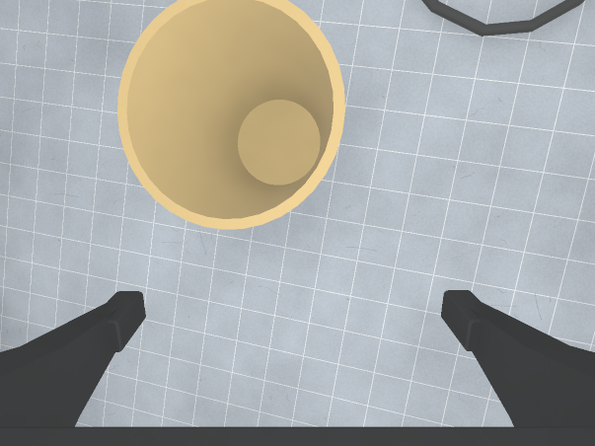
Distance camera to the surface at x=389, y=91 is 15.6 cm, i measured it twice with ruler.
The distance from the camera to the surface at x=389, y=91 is 15.6 cm.
